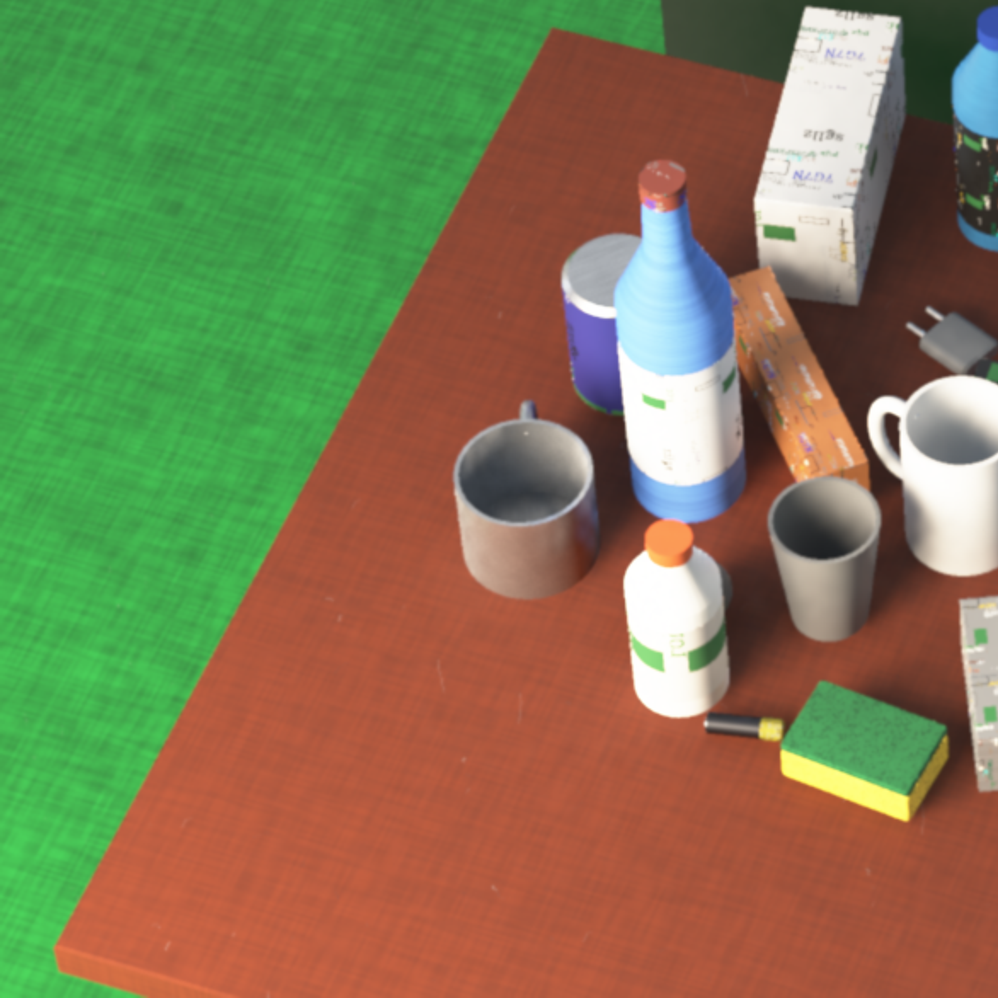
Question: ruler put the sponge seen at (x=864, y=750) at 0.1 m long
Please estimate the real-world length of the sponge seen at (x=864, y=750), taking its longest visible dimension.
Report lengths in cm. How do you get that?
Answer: Real size ≈ 10.0 cm (from the question)
So the length is 10.0 cm.
